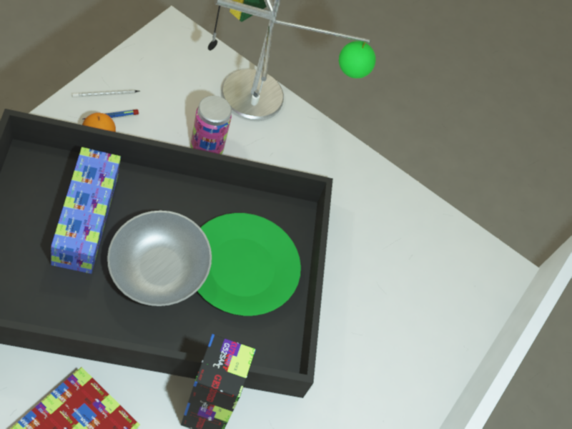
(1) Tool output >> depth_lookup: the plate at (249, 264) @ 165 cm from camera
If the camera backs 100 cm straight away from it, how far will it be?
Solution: 265 cm.
